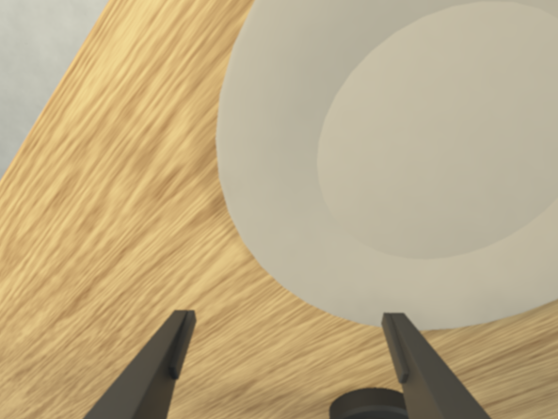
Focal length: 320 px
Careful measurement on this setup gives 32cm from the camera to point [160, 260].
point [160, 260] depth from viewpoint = 32cm
